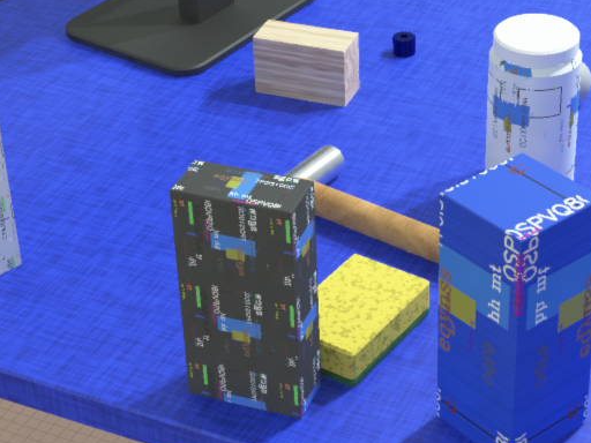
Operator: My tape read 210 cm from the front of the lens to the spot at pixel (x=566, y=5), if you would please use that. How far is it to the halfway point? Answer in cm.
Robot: Going by the figure you gave, it's 105 cm.
